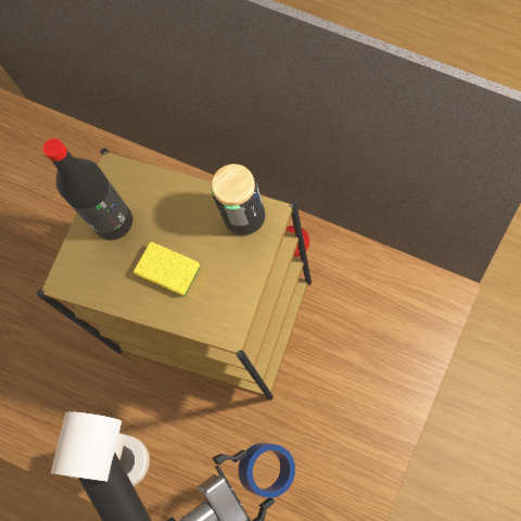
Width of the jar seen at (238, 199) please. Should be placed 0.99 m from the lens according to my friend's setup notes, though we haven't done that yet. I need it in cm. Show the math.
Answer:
Distance from the camera ≈ 131.5 cm
Opposite edges: (217, 206), (258, 192)
Apparent size = √((258 − 217)² + (206 − 192)²) = 43 px
Focal length ≈ 780 px
True size = distance from the camera × apparent size / focal length = 131.5 × 43 / 780 = 7.2 cm
